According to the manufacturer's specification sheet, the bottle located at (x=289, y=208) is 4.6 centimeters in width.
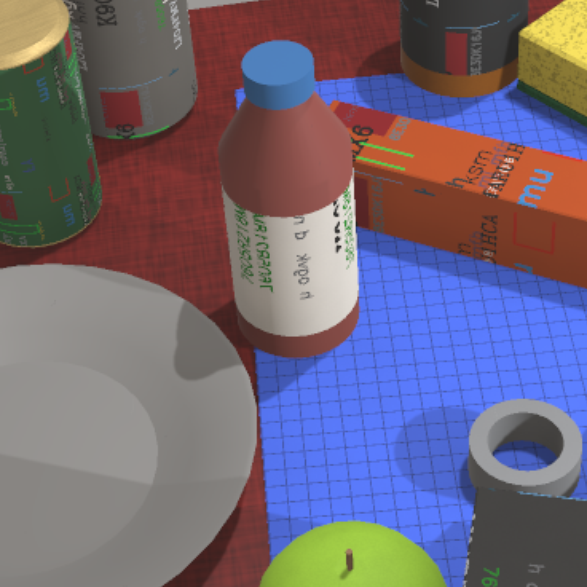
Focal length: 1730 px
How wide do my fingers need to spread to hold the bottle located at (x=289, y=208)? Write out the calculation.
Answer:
Real size ≈ 4.6 cm, as given
Answer: 4.6 cm
